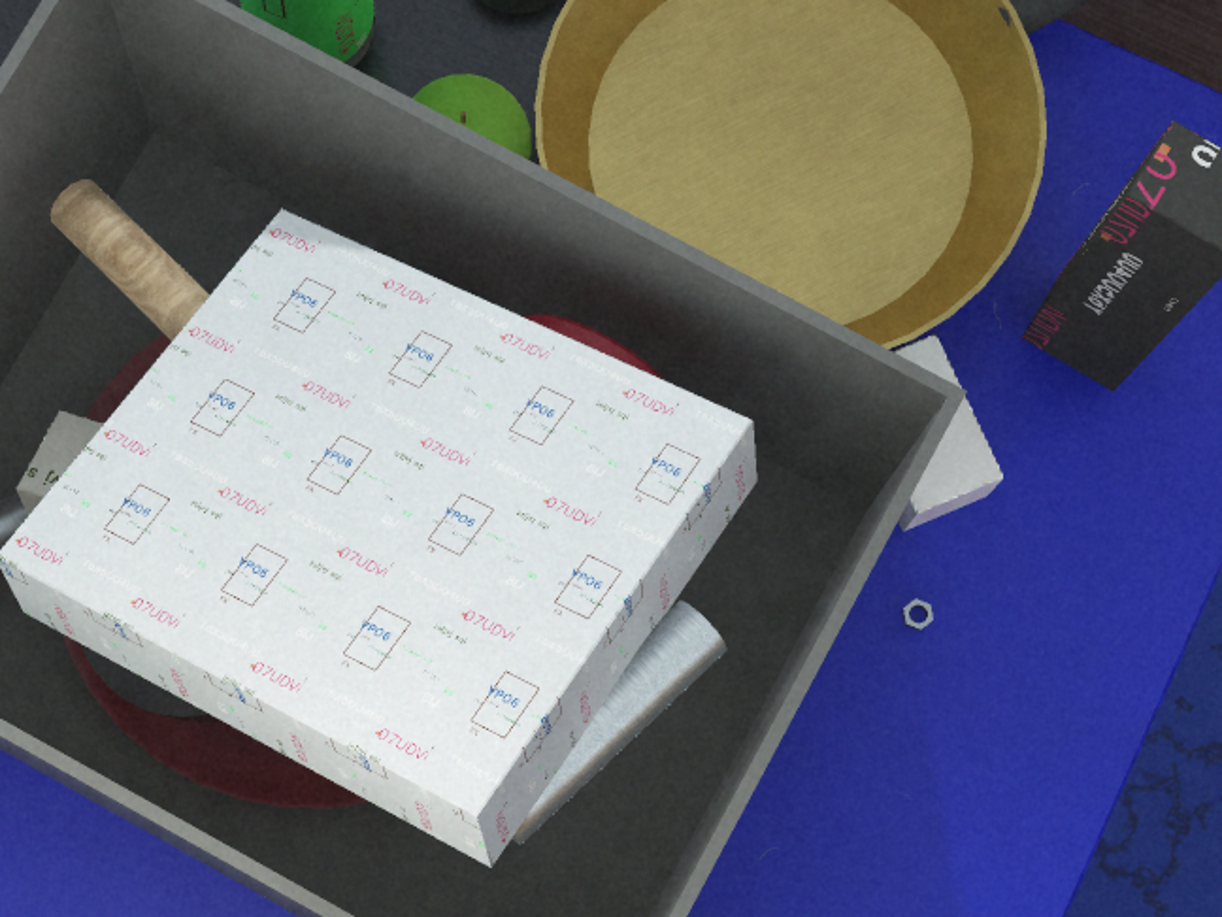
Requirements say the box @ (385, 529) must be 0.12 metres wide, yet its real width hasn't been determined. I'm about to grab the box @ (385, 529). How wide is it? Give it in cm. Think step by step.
Distance from the camera: about 104.4 cm
Endpoints: (140, 381), (634, 650)
Span in the image = sqrt((634 - 140)^2 + (650 - 381)^2) = 562 px
Focal length: about 2670 px
Actual span = distance from the camera * span in the image / focal length = 104.4 * 562 / 2670 = 22.0 cm
